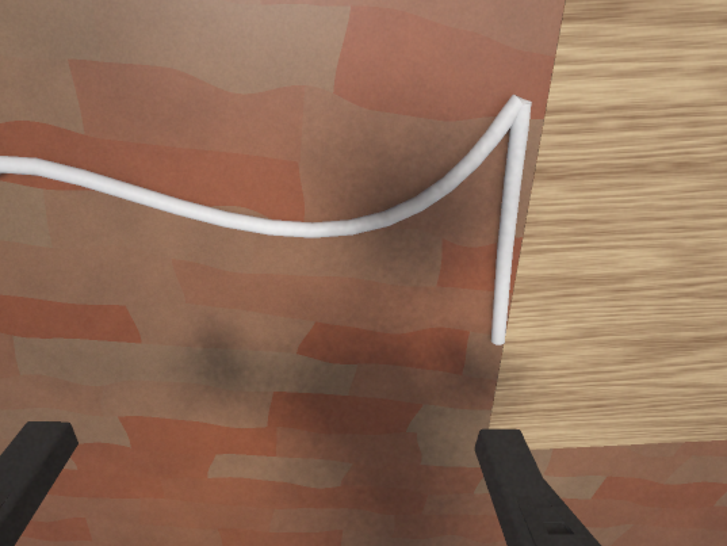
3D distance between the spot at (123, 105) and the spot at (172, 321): 0.093 m
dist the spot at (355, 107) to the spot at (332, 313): 0.089 m
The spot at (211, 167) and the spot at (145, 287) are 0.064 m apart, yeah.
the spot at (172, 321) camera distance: 0.191 m
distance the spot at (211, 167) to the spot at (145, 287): 0.064 m
